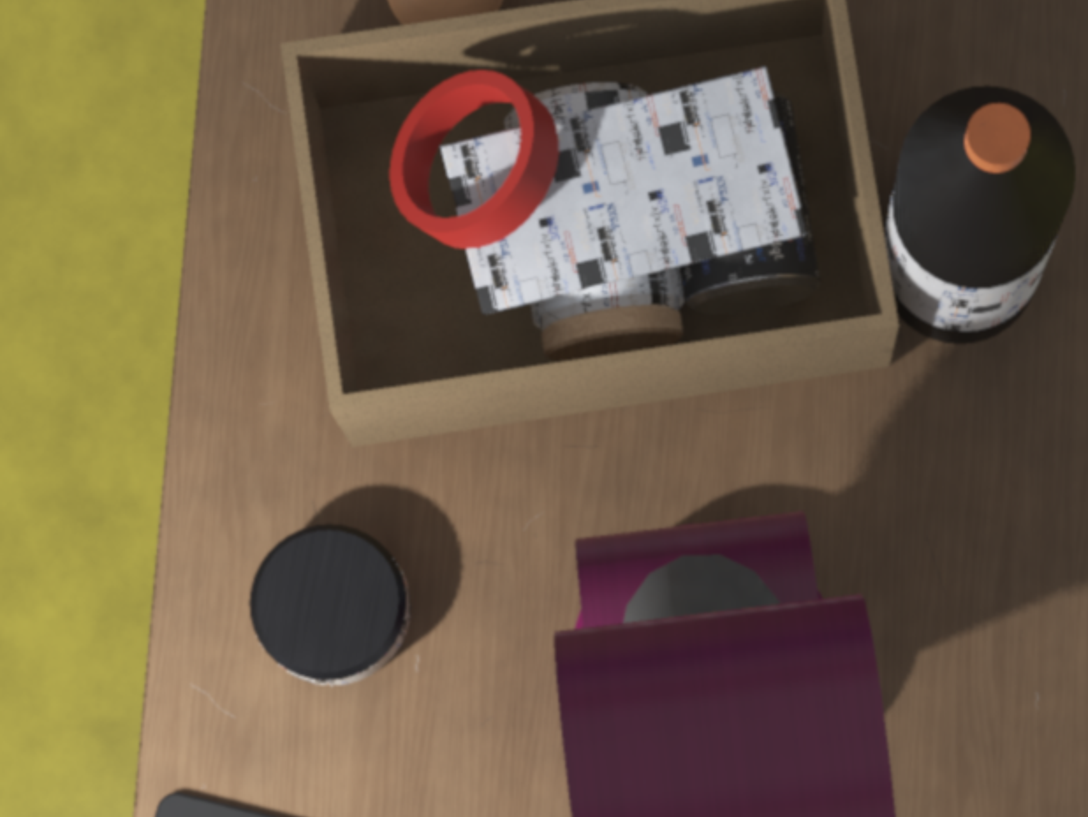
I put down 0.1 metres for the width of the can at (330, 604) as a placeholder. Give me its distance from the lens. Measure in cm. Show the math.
Real size ≈ 8.5 cm
Opposite edges: (250, 604), (409, 604)
Size in the image = 409 - 250 = 159 px
Focal length ≈ 3770 px
Depth = focal length * real size / size in the image = 3770 * 8.5 / 159 = 201.5 cm
